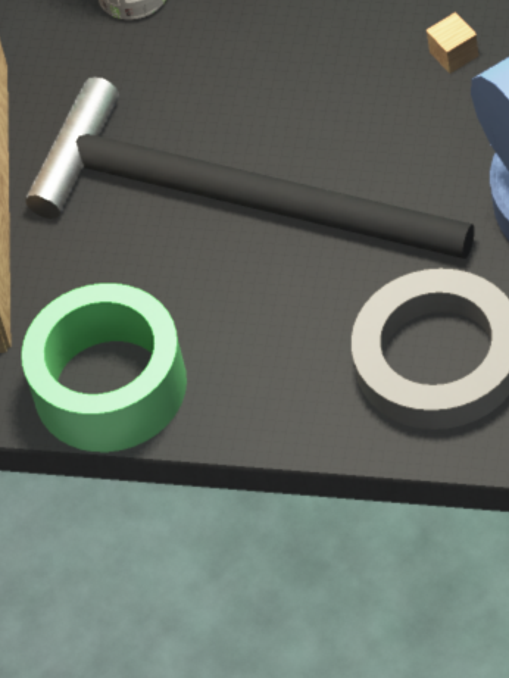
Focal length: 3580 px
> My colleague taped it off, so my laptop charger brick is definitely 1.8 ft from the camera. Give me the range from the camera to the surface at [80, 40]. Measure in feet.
Estimated at 8.7 ft.
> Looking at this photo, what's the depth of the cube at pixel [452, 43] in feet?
It's roughly 8.4 ft from the lens.
